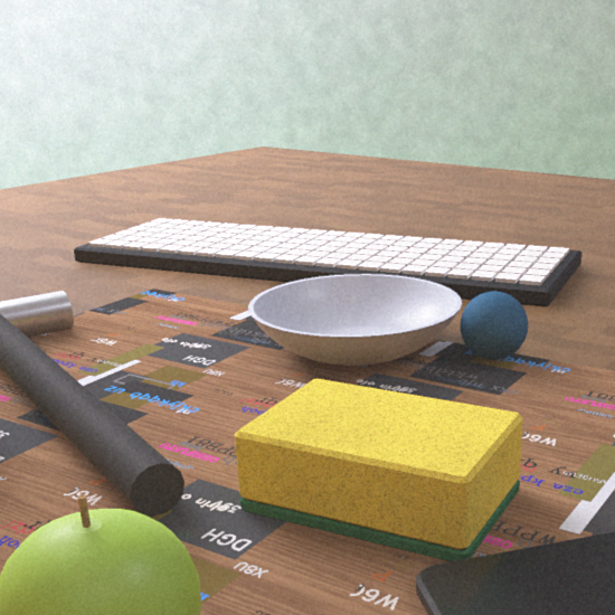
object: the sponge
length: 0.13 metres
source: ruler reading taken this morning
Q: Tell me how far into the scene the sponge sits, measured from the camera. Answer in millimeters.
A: Approx. 373 millimeters
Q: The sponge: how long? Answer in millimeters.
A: 130 millimeters
